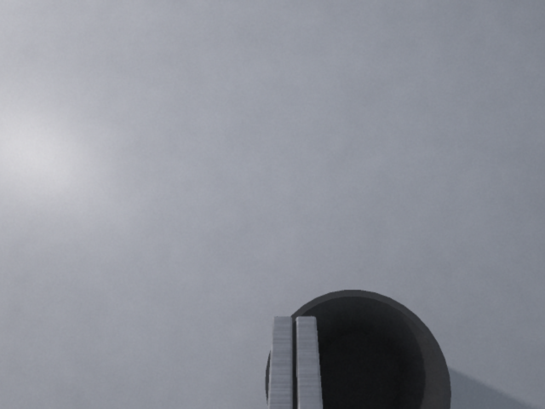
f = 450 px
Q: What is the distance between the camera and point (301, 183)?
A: roughly 329 millimeters
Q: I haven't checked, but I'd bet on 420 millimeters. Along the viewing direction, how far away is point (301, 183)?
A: roughly 329 millimeters
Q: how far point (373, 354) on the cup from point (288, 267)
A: roughly 79 millimeters
